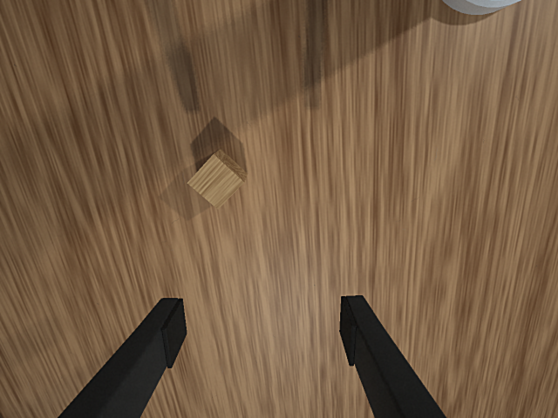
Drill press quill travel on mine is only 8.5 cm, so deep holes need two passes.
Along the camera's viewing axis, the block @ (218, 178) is 22.5 cm out.
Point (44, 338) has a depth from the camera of 31 cm.
